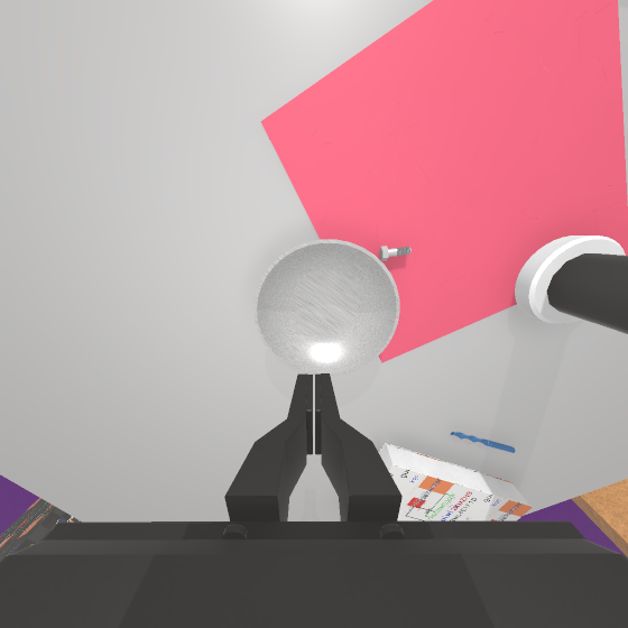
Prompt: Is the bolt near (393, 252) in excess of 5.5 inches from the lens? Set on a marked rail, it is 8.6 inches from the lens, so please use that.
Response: yes

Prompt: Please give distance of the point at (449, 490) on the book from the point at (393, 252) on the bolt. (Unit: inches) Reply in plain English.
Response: 13.3 inches

